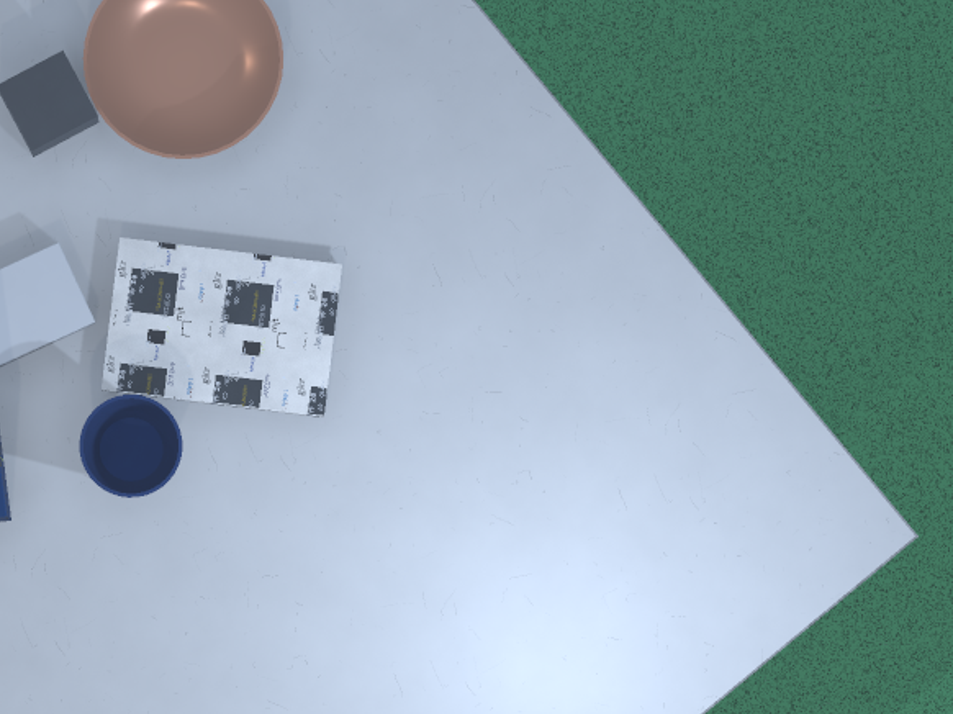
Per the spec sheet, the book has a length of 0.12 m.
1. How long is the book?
It's 0.12 m long.
